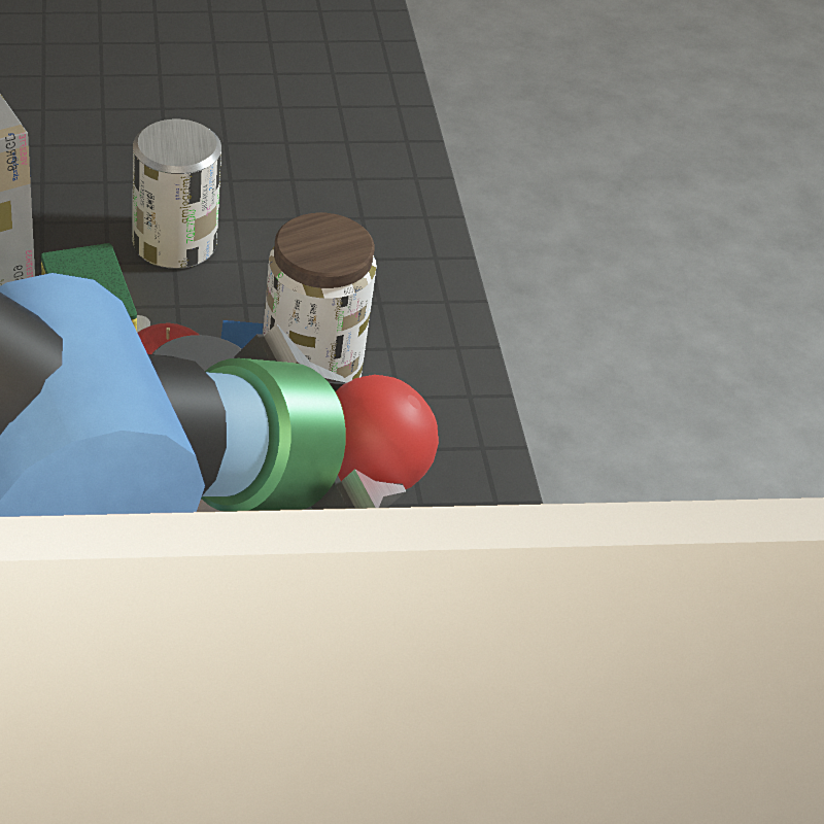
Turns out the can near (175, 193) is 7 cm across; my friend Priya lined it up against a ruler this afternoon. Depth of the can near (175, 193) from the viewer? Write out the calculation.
Physical size = 7.0 cm (given)
Endpoints: (133, 194), (218, 194)
Size in pixels = 218 − 133 = 85 px
Focal length ≈ 1670 px
Distance = focal length × physical size / size in pixels = 1670 × 7.0 / 85 = 137.5 cm
